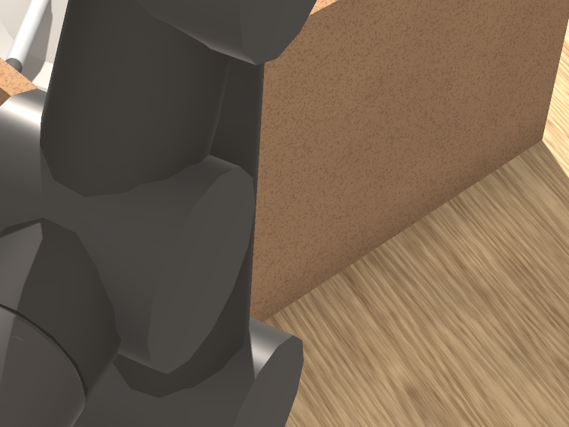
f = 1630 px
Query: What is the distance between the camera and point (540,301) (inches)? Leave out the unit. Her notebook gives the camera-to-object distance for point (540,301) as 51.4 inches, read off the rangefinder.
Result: 51.4
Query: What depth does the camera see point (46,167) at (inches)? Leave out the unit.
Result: 32.1
